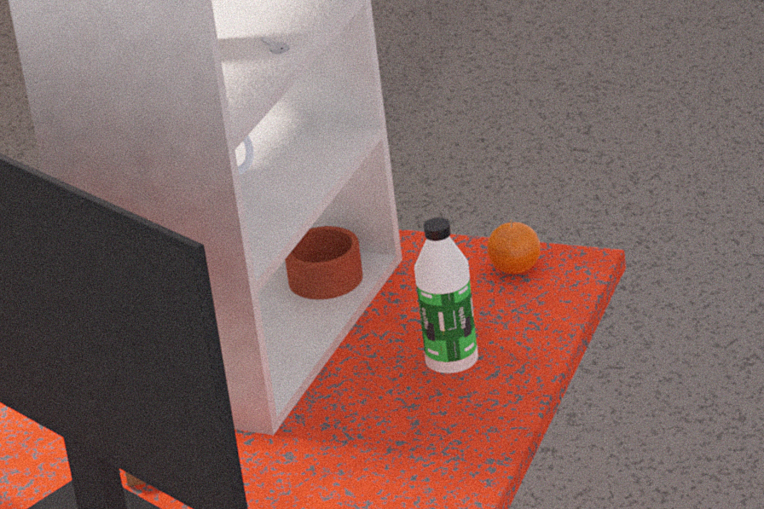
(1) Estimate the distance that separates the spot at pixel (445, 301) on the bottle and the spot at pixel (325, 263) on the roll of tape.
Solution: 0.22 meters
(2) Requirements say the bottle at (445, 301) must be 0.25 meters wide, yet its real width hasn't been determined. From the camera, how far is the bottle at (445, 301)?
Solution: 2.94 meters
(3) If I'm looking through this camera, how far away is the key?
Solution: 2.91 meters
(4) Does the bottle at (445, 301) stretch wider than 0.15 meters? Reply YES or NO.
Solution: NO
